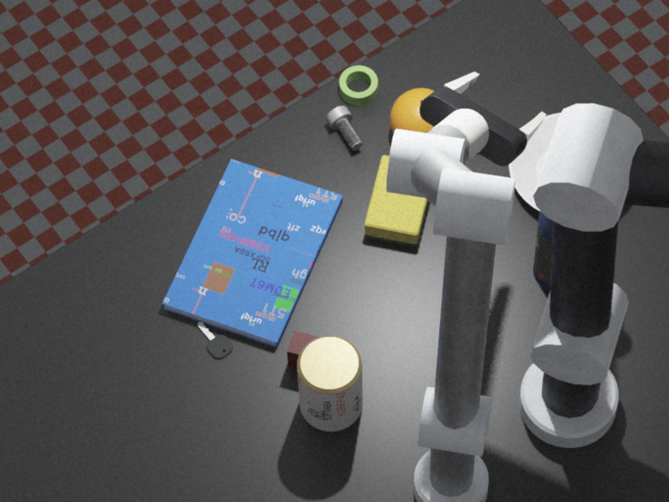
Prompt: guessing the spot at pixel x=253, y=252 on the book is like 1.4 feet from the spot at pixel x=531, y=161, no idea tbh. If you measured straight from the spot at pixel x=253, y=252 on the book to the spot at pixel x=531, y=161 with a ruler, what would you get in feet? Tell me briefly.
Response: Roughly 1.2 feet.

